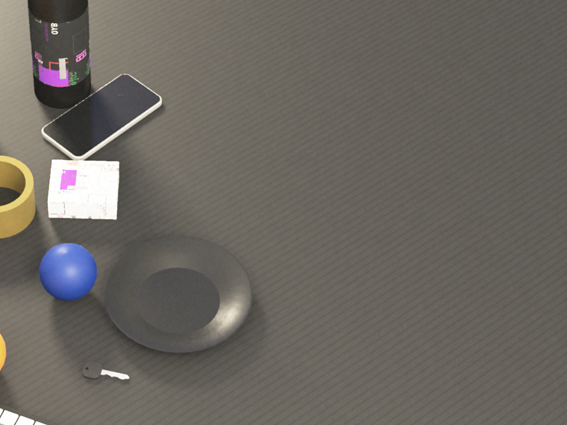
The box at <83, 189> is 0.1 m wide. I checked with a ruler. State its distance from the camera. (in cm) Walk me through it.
Actual size ≈ 10.0 cm (as stated)
Endpoints: (49, 188), (117, 190)
Size in pixels = √((117 − 49)² + (190 − 188)²) = 68 px
Focal length ≈ 1530 px
Depth = focal length × actual size ÷ size in pixels = 1530 × 10.0 ÷ 68 = 225.0 cm
